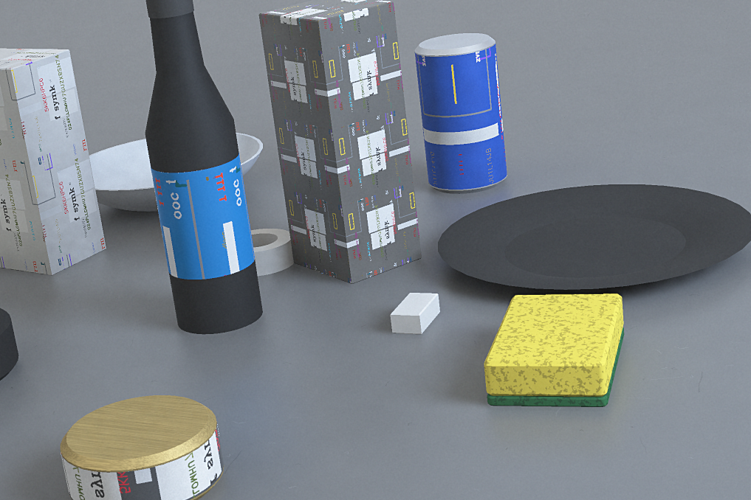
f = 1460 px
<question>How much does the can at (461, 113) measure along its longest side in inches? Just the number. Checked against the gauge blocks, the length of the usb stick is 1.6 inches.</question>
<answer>5.1</answer>
